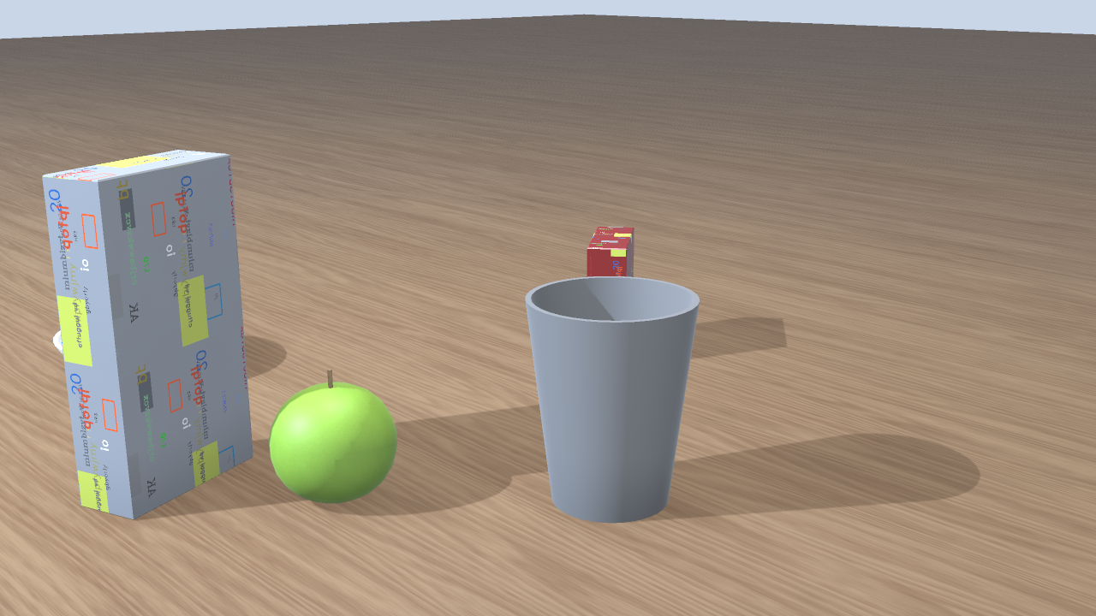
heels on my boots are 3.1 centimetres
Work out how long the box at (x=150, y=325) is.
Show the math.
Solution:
Distance from the camera ≈ 65.2 cm
Endpoints: (135, 157), (175, 497)
Apparent size = √((175 − 135)² + (497 − 157)²) = 342 px
Focal length ≈ 1220 px
True size = distance from the camera × apparent size ÷ focal length = 65.2 × 342 ÷ 1220 = 18.3 cm
